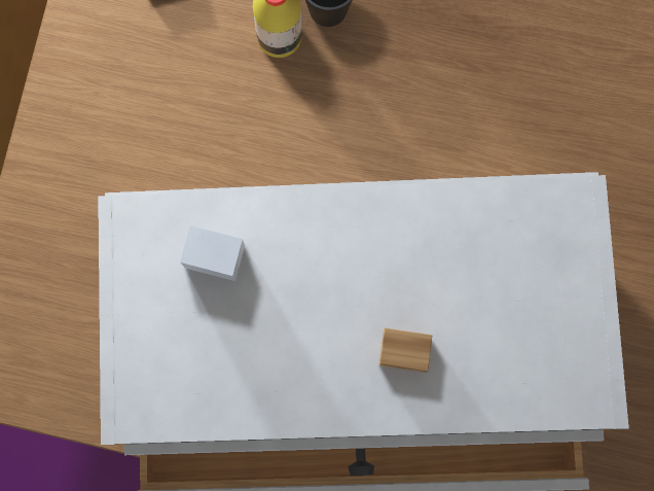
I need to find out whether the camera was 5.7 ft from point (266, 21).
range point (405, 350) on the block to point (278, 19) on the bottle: 1.5 ft
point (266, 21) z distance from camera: 5 ft
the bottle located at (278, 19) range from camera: 5 ft
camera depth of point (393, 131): 5.4 ft
